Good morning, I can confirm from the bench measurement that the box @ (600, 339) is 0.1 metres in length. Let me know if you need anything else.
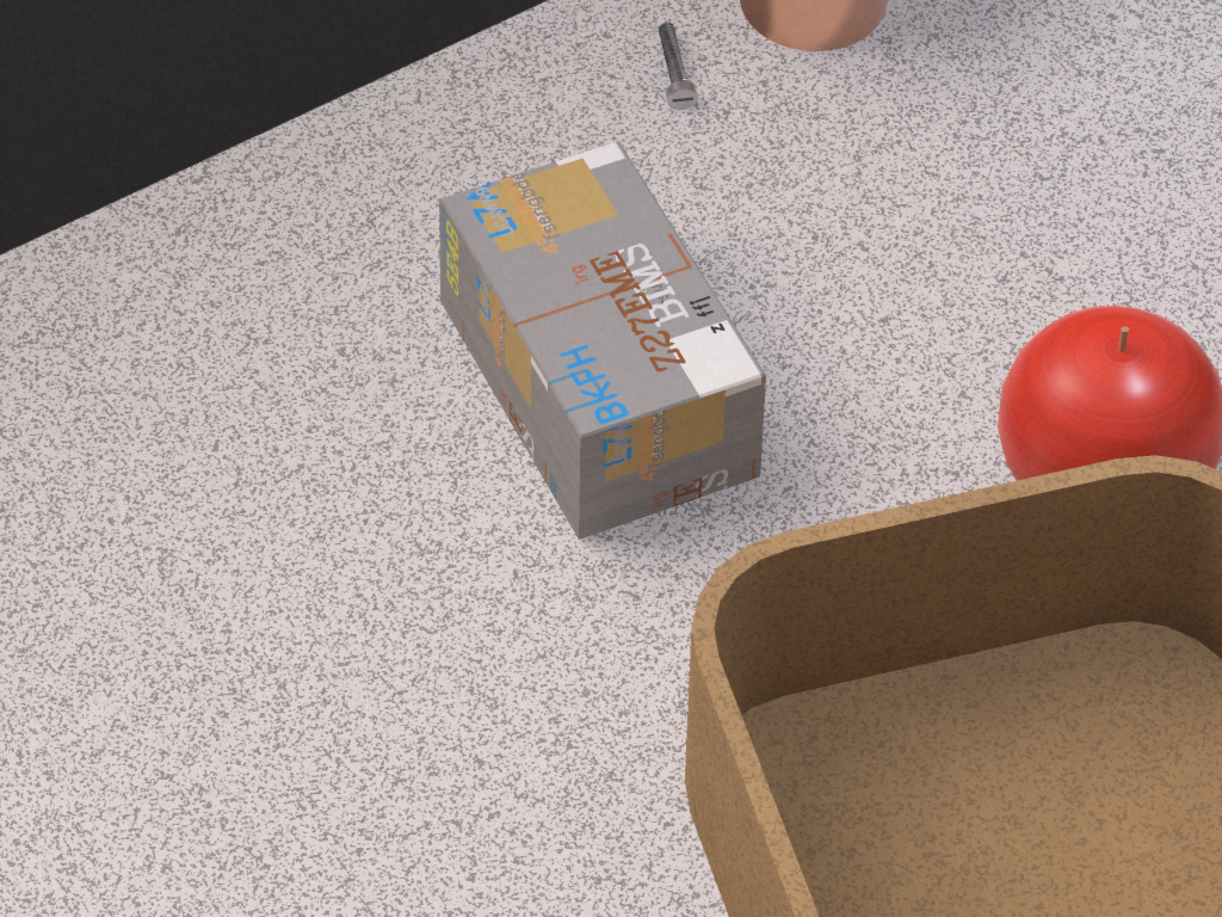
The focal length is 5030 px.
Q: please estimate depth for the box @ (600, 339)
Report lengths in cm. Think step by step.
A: Actual size ≈ 10.0 cm (given)
Endpoints: (509, 176), (695, 498)
Size in the image = √((695 − 509)² + (498 − 176)²) = 372 px
Depth = focal length × actual size / size in the image = 5030 × 10.0 / 372 = 135.2 cm
